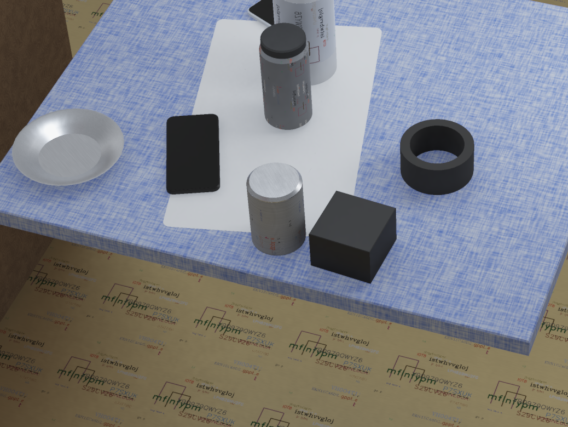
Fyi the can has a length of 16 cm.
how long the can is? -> 16 cm
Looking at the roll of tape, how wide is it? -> about 13 cm
